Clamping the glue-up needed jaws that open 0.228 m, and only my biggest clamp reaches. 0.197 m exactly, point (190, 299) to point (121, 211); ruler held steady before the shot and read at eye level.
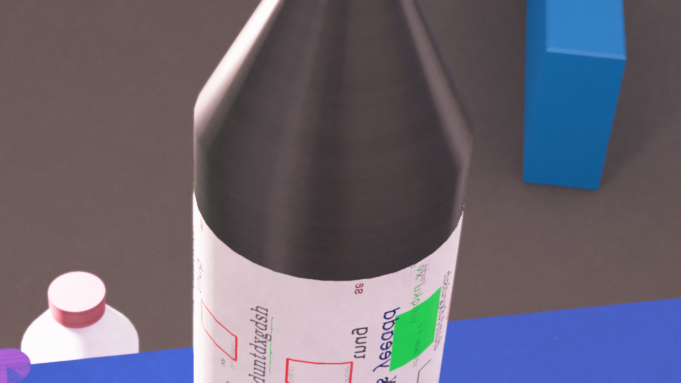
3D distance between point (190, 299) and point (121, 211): 0.197 m.
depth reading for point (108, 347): 0.95 m.
